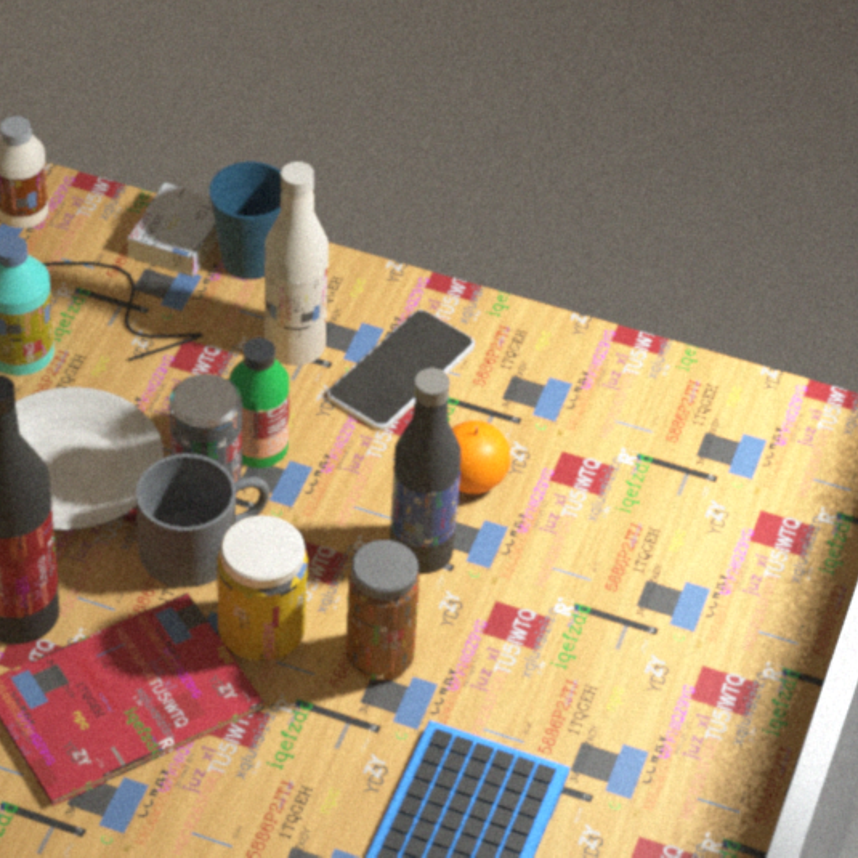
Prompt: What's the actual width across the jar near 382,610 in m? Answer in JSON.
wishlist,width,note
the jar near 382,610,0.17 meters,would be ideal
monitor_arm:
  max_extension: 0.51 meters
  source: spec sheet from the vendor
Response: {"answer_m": 0.06}

